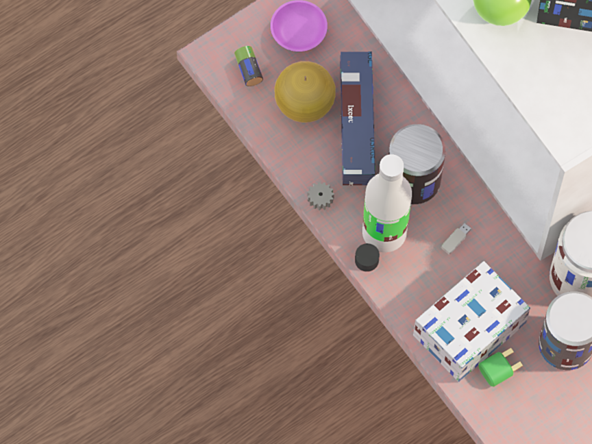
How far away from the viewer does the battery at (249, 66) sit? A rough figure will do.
347 cm
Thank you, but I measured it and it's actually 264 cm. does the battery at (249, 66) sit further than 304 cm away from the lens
no
